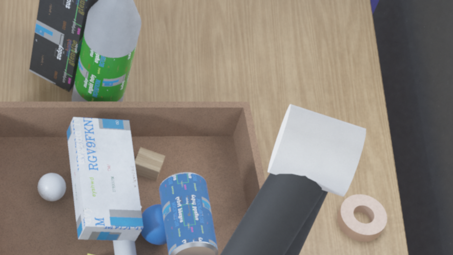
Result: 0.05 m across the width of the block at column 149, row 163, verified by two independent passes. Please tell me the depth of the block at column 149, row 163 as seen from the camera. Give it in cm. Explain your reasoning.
Actual span = 5.0 cm (as stated)
Opposite edges: (135, 159), (160, 168)
Span in pixels = √((160 − 135)² + (168 − 159)²) = 27 px
Focal length ≈ 1350 px
Depth = focal length × actual span ÷ span in pixels = 1350 × 5.0 ÷ 27 = 250.0 cm
